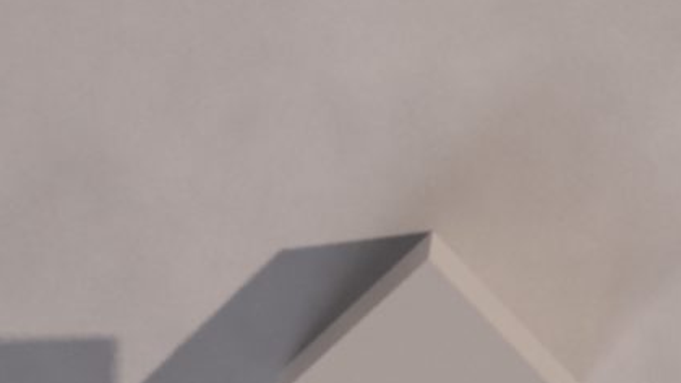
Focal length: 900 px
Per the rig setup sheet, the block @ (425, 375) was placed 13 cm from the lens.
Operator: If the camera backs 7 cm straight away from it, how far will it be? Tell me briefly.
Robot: That would be 20 cm.
